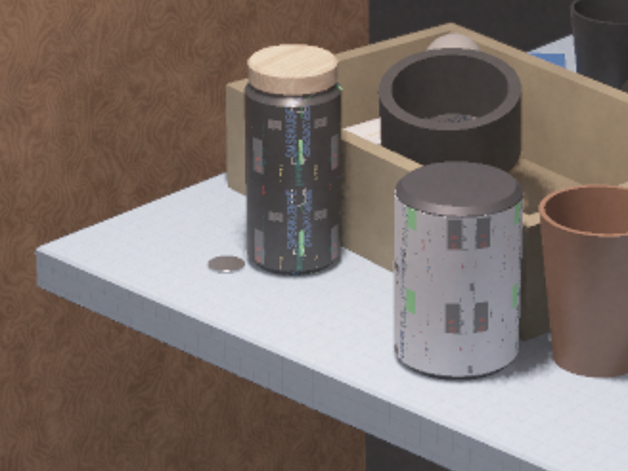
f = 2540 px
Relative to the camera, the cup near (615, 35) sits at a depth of 6ft.
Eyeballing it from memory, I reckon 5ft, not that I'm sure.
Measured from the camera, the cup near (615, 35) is 6ft away.
